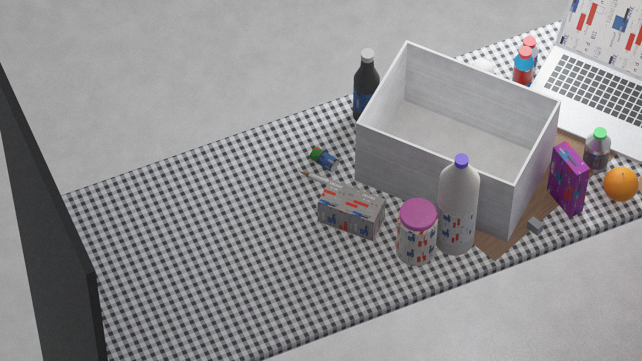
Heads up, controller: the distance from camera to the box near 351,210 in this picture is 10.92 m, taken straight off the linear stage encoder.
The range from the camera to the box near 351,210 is 10.92 m.
